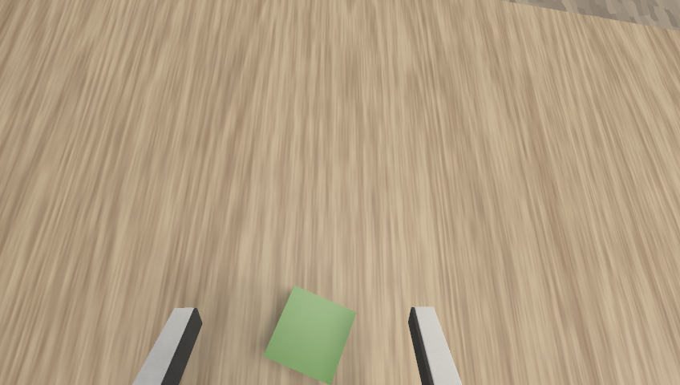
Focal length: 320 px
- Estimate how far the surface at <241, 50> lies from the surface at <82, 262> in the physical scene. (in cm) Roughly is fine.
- 19 centimetres.
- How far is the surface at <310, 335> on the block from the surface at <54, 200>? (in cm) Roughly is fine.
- 18 centimetres.
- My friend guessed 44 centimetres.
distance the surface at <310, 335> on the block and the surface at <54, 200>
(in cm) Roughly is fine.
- 18 centimetres.
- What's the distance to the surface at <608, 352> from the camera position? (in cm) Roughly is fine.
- 23 centimetres.
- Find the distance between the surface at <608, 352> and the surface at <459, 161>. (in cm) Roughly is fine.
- 17 centimetres.
